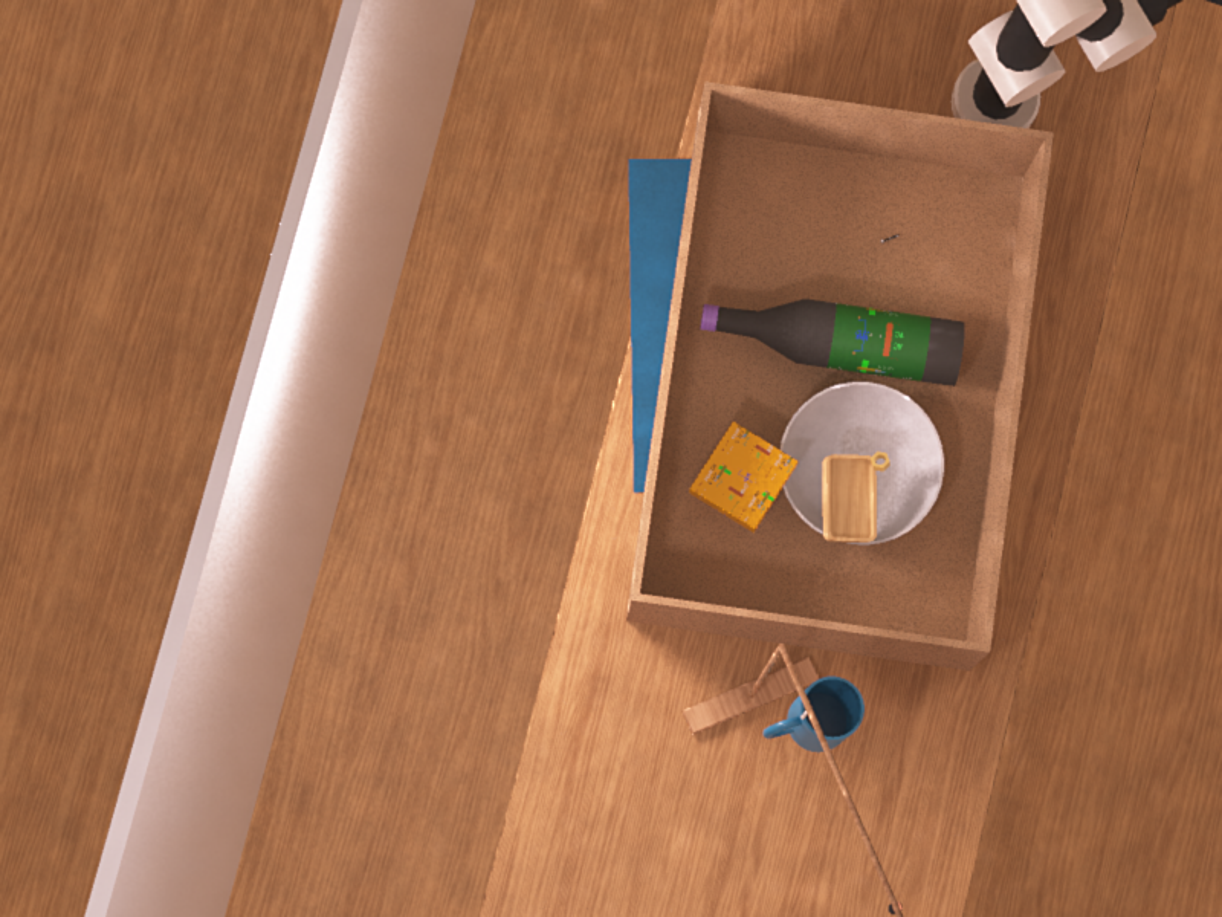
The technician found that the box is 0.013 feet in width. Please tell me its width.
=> Roughly 0.3 feet. The 0.013 feet figure must have the wrong number or unit.
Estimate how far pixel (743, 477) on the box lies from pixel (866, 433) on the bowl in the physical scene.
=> Around 0.6 feet, point to point.
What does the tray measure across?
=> Approximately 0.2 feet.
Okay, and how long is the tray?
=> About 0.3 feet.
